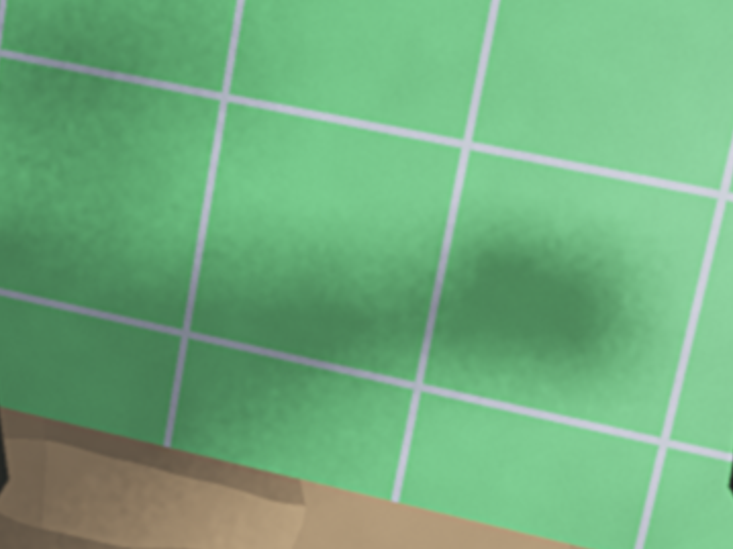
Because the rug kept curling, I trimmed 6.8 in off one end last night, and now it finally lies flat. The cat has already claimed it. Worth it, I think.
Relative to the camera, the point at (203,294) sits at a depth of 8.9 in.
